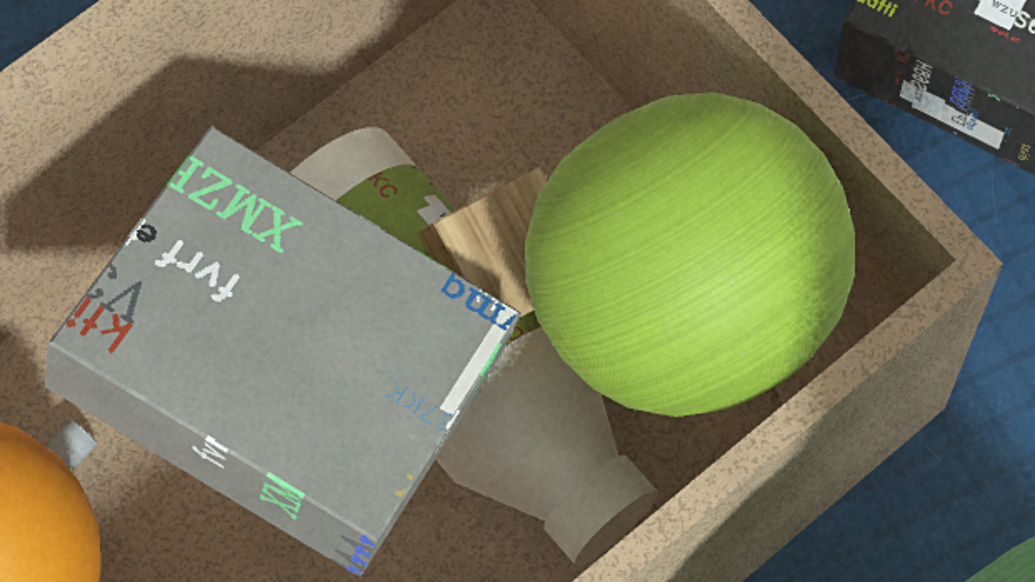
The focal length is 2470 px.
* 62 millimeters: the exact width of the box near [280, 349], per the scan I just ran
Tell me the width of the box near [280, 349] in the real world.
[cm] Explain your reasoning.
Physical size ≈ 6.2 cm, as given
No estimate is needed, so the answer is 6.2 cm.
